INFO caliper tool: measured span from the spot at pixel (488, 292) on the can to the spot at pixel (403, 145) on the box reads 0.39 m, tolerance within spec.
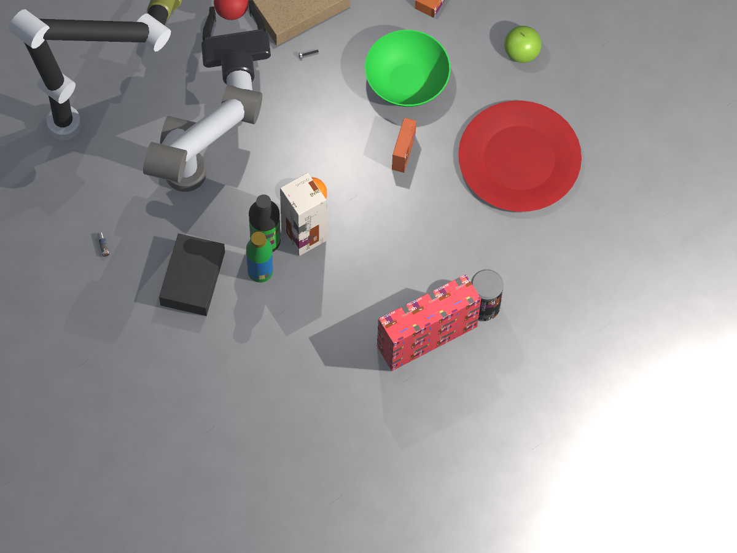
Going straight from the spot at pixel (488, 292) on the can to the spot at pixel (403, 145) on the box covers 0.39 m.
